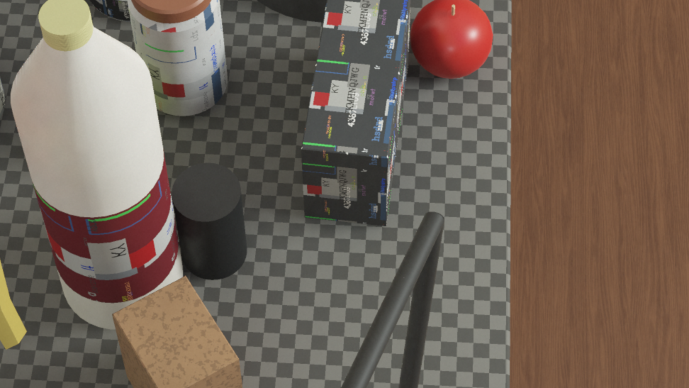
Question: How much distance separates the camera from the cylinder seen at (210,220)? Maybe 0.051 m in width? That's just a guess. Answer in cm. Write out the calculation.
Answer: Real span ≈ 4.7 cm
Edge pixels: (176, 226), (243, 216)
Apparent span = √((243 - 176)² + (226 - 216)²) = 68 px
Focal length ≈ 1780 px
Distance = focal length · real span / apparent span = 1780 · 4.7 / 68 = 123.0 cm
